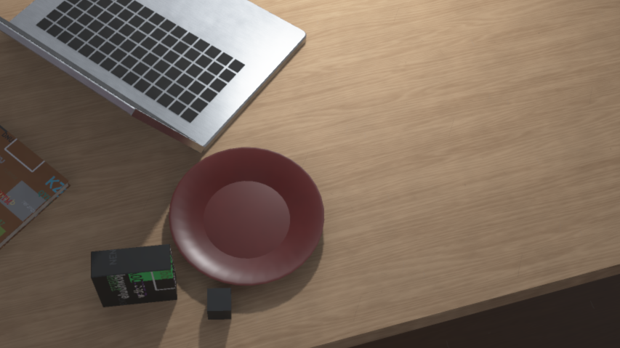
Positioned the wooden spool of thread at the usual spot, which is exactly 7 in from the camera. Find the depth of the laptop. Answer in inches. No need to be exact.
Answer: 41 in or so.
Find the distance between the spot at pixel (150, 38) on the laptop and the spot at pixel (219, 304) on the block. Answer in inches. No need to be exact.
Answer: 15 in
